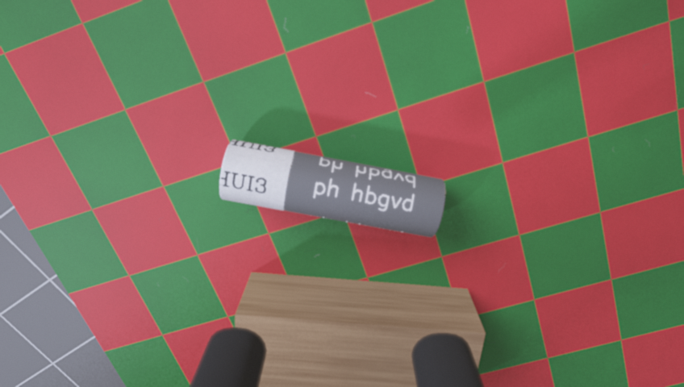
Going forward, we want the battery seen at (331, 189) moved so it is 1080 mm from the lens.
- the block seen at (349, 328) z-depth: 147 mm.
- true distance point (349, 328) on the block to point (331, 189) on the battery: 43 mm.
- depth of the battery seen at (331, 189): 138 mm.
